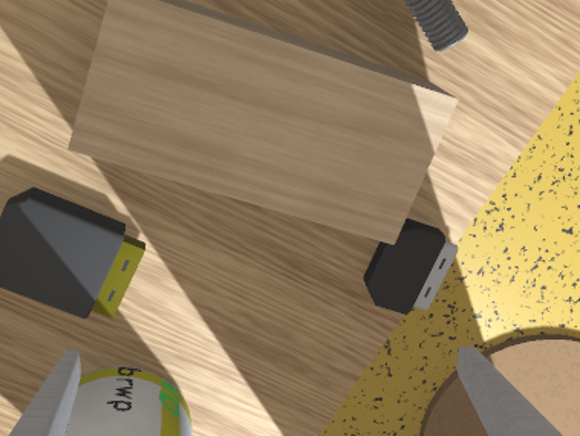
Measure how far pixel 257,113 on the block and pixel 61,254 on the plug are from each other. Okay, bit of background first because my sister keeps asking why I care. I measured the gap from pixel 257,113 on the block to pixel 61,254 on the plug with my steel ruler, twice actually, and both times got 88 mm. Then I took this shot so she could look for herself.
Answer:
88 mm
